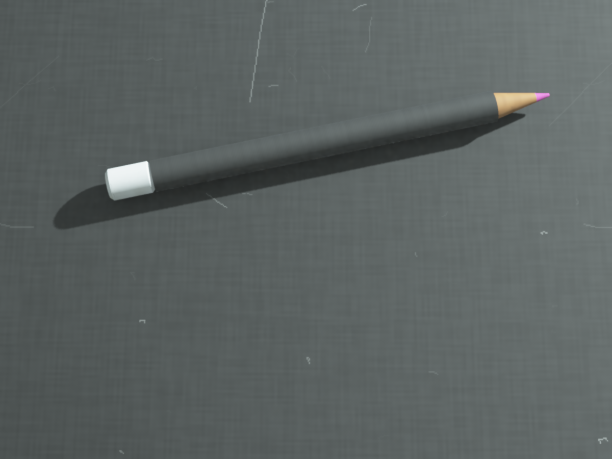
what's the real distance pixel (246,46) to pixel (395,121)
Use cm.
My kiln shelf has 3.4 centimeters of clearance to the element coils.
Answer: 5.5 centimeters
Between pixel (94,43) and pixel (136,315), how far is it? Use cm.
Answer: 8.9 centimeters
